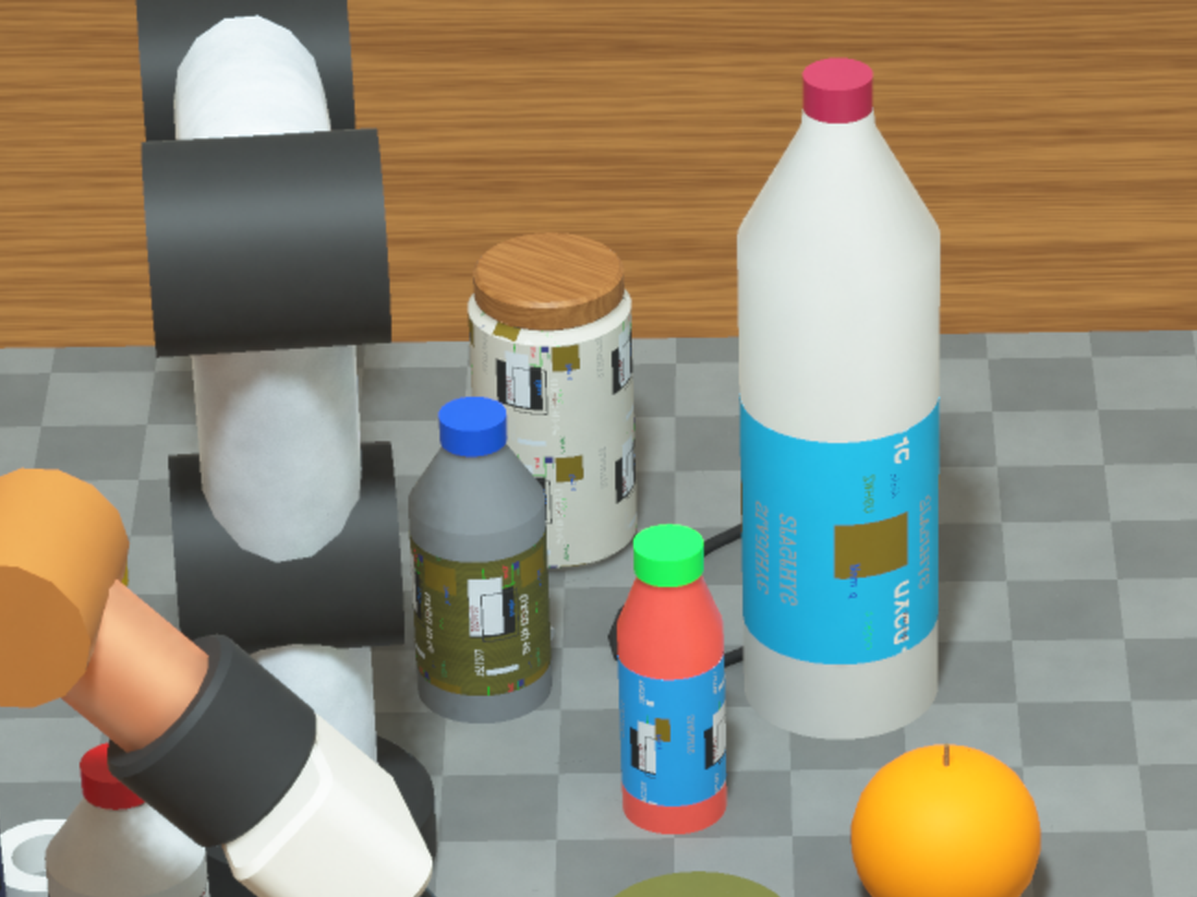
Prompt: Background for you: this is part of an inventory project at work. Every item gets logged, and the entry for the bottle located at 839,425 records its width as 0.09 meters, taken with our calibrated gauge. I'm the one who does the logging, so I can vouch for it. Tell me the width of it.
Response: For the bottle located at 839,425, the width is 0.09 meters.

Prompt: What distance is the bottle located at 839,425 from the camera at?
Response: Along the camera's viewing axis, the bottle located at 839,425 is 2.63 meters out.

